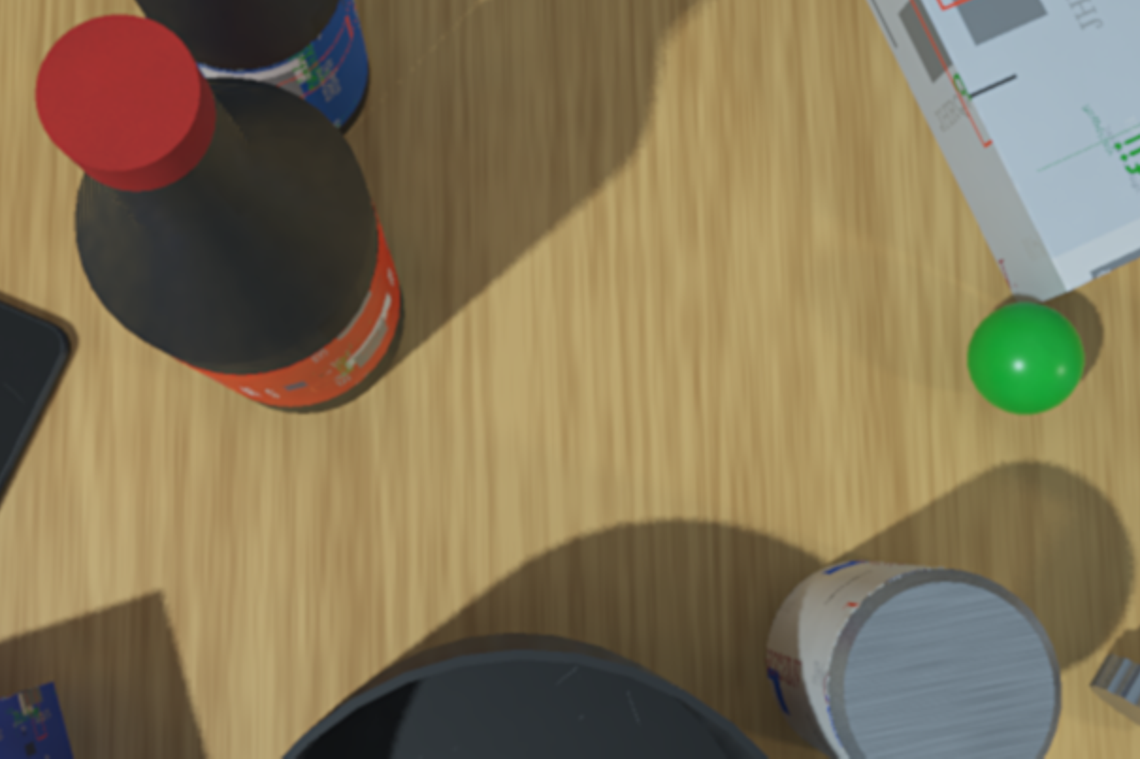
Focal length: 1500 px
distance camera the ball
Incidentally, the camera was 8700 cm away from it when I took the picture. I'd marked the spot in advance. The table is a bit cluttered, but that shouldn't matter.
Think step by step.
8700 cm can't be right, so I'll go by the picture.
Actual size ~ 4.2 cm
Opposite edges: (985, 318), (1066, 399)
Size in the image = sqrt((1066 - 985)**2 + (399 - 318)**2) = 115 px
Distance from the camera = focal length * actual size / size in the image = 1500 * 4.2 / 115 = 54.8 cm
